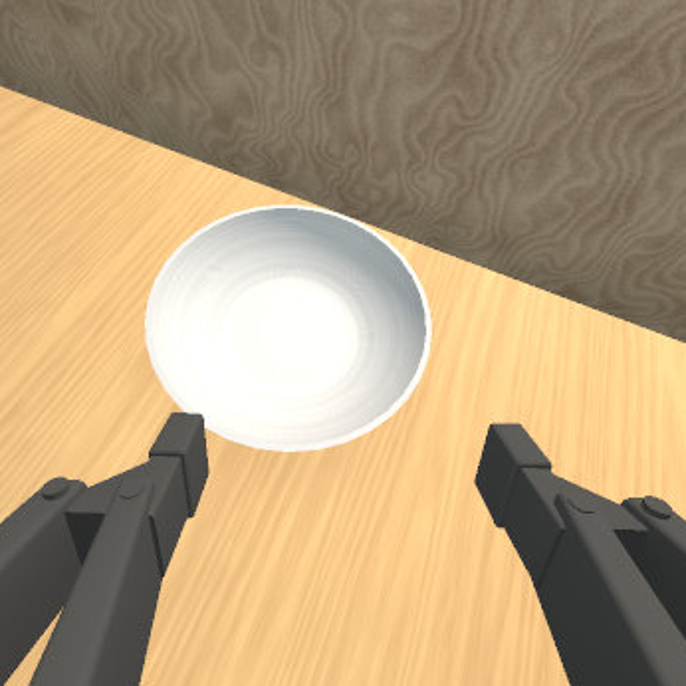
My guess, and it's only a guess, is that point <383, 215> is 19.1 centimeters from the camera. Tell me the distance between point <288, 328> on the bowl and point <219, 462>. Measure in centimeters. Roughly 8.4 centimeters.
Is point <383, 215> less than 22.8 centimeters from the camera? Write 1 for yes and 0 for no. 0
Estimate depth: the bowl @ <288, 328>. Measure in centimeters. The bowl @ <288, 328> sits about 22.4 centimeters away.
